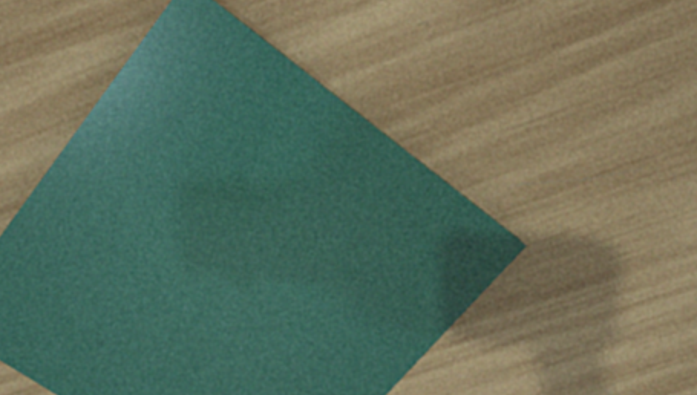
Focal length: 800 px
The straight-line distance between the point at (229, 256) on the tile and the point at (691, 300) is 0.113 m.
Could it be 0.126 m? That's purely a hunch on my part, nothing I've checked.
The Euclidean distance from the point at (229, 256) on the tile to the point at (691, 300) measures 0.113 m.
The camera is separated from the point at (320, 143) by 0.175 m.
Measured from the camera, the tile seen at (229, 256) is 0.18 m away.
